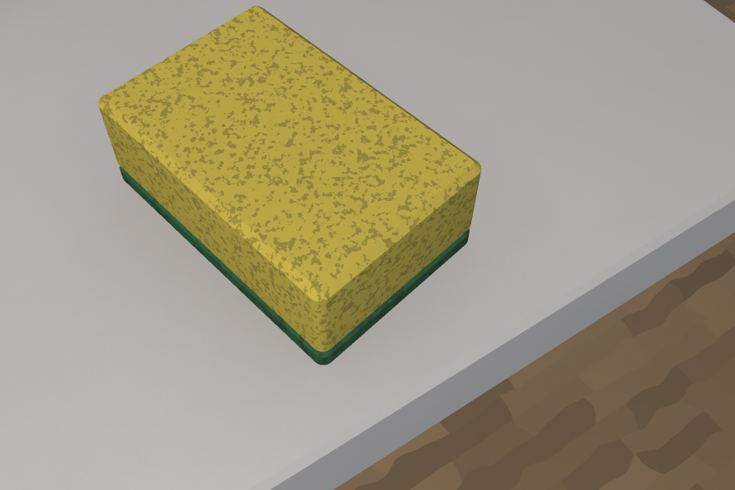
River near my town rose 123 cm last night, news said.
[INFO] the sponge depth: 20 cm
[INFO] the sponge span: 9 cm
